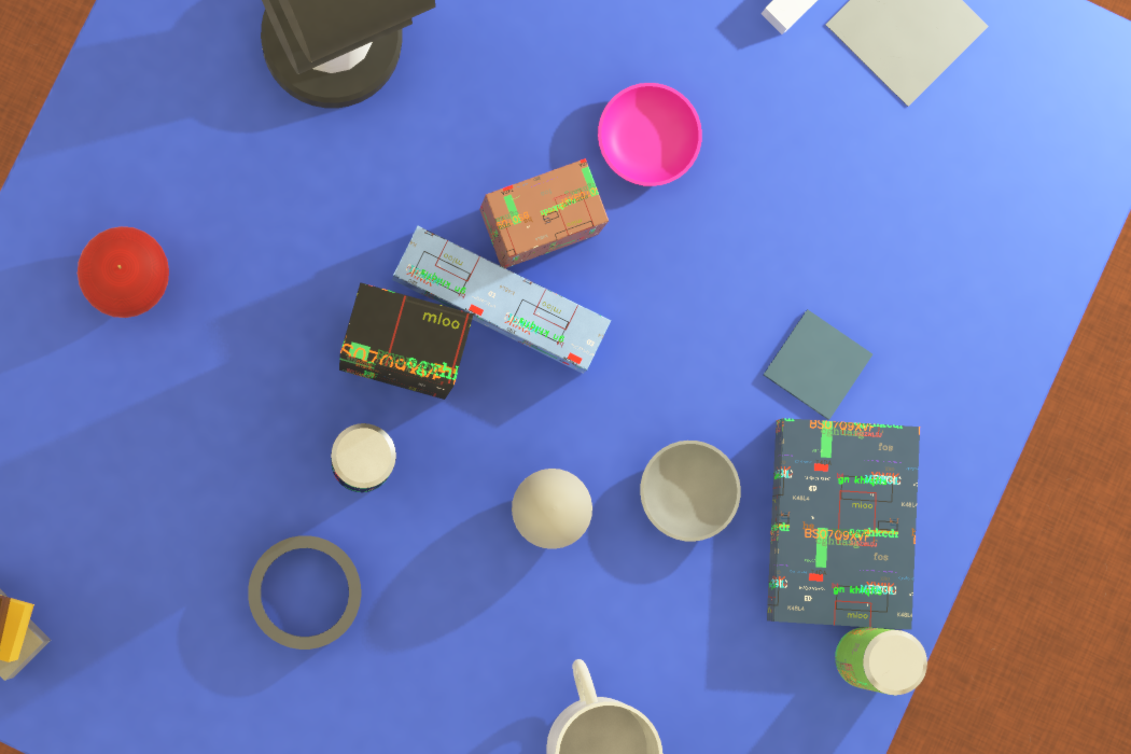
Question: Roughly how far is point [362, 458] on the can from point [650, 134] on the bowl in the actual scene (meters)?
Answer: ~0.41 meters

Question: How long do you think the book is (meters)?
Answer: ~0.17 meters

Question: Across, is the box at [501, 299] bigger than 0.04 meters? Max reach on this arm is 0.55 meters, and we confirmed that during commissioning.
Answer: yes

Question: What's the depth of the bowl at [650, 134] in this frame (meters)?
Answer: ~2.4 meters

